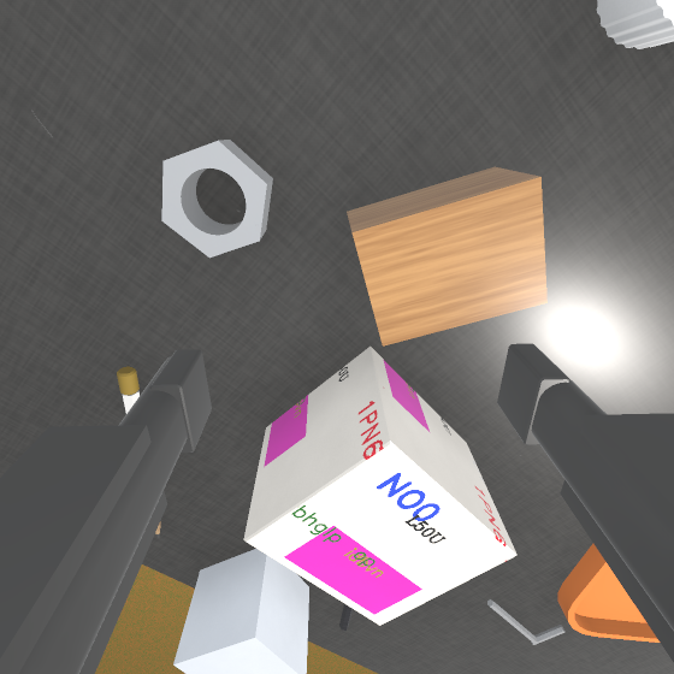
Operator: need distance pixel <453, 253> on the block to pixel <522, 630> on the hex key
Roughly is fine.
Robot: 0.35 m.
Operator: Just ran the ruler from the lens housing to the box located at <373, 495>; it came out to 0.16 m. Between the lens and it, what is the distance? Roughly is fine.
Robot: 0.16 m.
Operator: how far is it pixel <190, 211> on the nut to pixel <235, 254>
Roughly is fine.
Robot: 0.03 m.
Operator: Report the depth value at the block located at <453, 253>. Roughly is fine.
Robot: 0.15 m.
